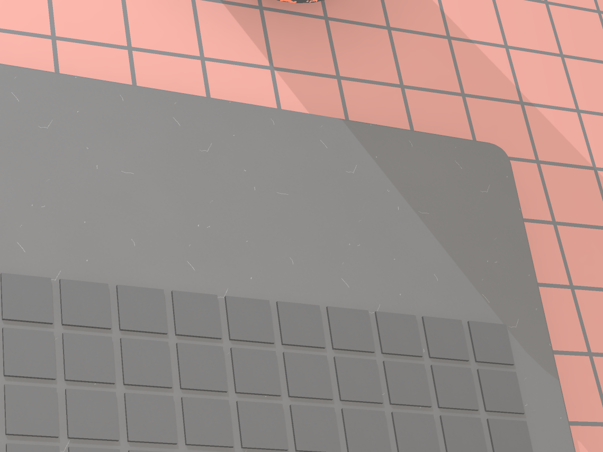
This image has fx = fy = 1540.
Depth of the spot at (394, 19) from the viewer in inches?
About 25.1 in.
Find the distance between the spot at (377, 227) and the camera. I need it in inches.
Looks like 22 in.
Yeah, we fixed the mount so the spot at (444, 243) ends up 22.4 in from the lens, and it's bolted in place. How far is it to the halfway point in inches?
Going by the figure you gave, it's 11.2 in.
